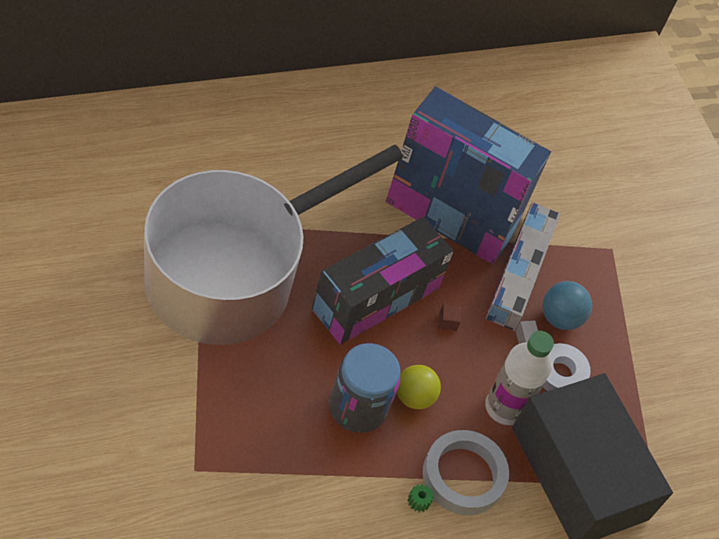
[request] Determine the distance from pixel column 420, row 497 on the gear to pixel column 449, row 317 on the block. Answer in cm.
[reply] About 26 cm
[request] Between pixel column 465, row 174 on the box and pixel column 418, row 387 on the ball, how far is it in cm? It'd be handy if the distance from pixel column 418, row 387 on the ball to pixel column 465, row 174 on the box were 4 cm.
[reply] About 30 cm
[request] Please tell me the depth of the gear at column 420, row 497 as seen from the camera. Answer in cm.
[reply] About 161 cm
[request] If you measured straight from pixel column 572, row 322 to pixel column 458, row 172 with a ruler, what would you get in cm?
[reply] About 25 cm
